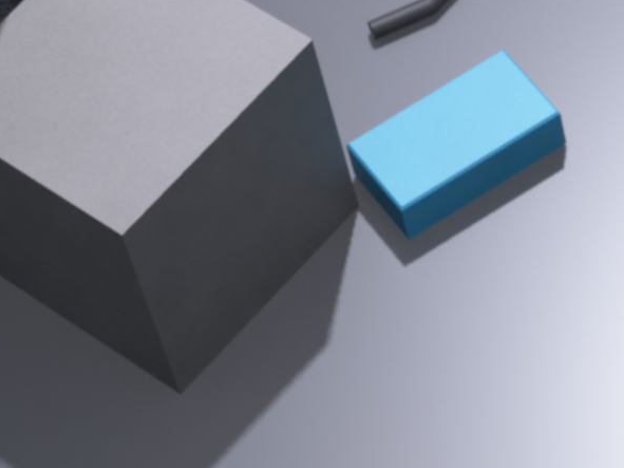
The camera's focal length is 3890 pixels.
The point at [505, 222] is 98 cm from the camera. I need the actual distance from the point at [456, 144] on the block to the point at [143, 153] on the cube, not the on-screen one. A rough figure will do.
Roughly 9 cm
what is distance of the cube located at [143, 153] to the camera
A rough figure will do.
Roughly 92 cm
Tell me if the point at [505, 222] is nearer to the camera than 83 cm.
No
